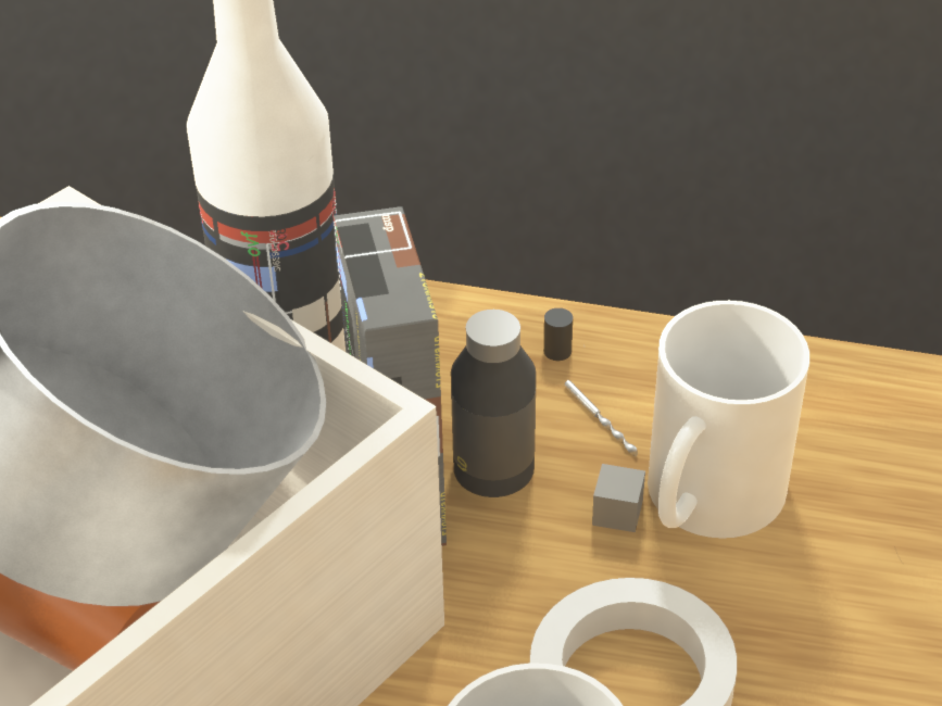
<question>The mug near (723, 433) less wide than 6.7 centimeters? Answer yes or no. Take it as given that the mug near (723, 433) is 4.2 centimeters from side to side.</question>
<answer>yes</answer>
